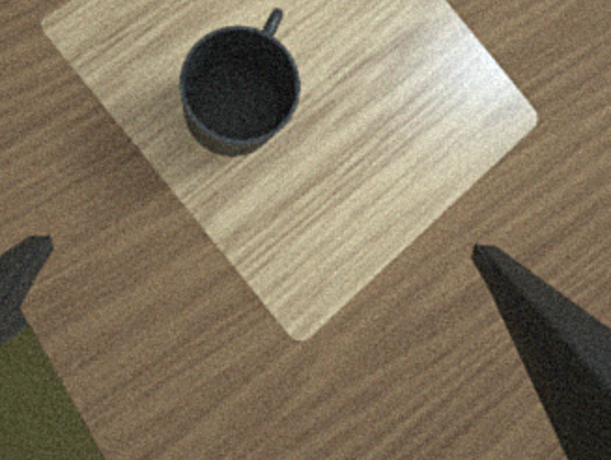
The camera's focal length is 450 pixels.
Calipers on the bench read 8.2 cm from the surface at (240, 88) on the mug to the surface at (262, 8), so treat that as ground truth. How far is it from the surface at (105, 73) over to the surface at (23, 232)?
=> around 14.9 cm
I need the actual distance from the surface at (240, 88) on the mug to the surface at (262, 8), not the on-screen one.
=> 8.2 cm
